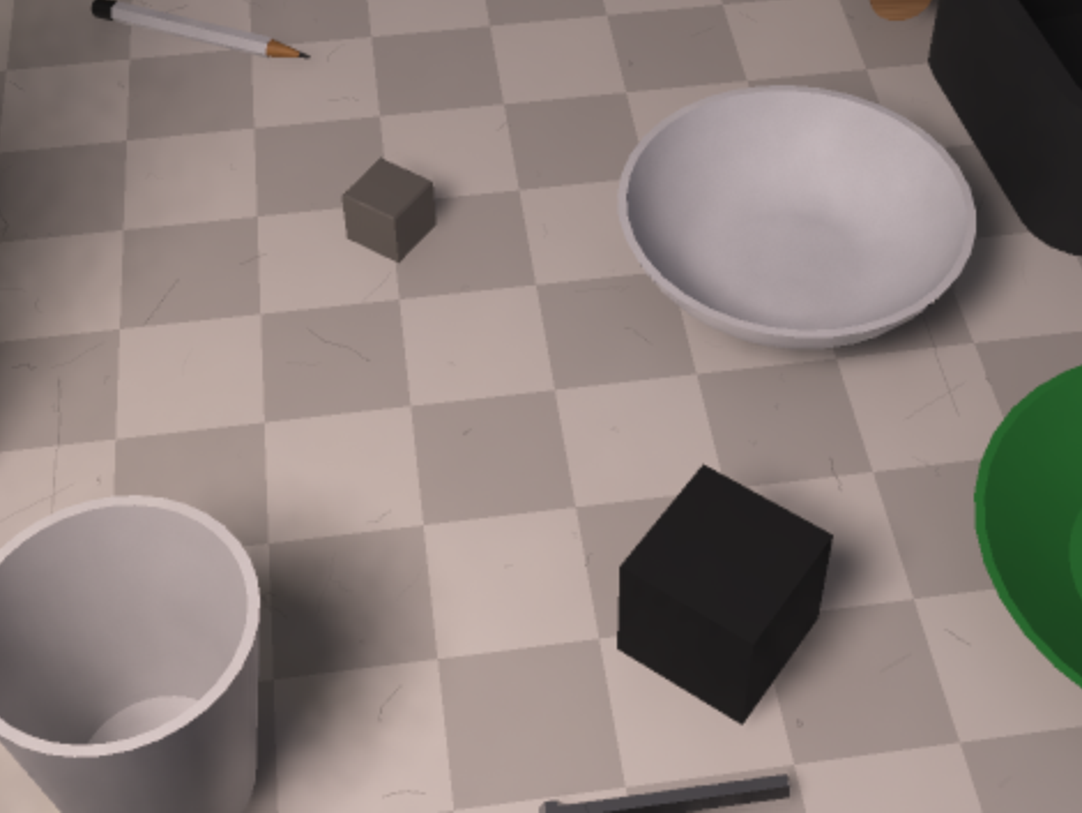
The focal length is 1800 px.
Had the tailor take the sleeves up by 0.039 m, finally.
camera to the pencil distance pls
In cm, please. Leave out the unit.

70.8

